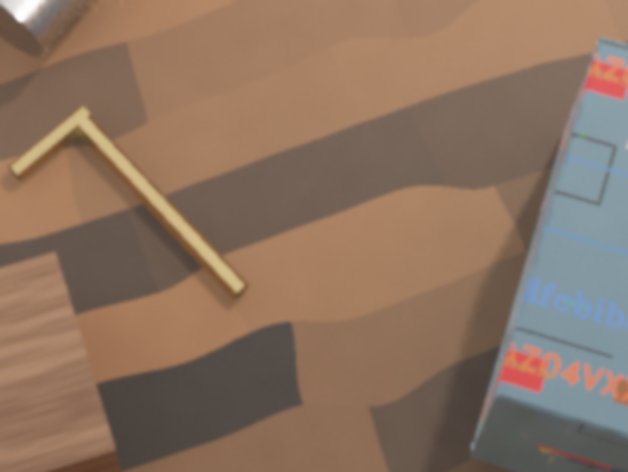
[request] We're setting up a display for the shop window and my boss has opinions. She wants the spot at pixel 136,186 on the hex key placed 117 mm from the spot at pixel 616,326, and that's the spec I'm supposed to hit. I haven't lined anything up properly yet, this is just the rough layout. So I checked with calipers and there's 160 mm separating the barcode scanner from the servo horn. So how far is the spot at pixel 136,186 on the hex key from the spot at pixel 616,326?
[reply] 138 mm
